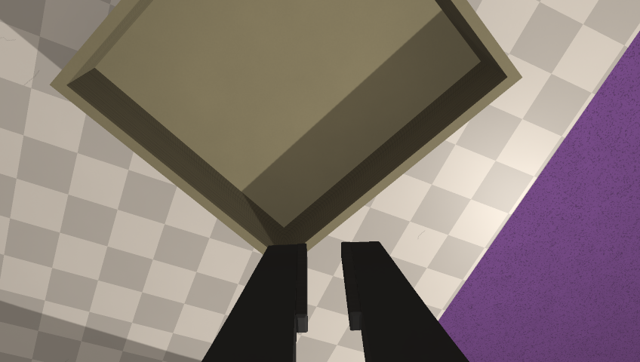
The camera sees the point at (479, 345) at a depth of 1.619 m.
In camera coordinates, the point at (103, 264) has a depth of 0.295 m.
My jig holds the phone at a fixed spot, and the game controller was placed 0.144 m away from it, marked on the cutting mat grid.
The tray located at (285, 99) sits 0.25 m from the camera.
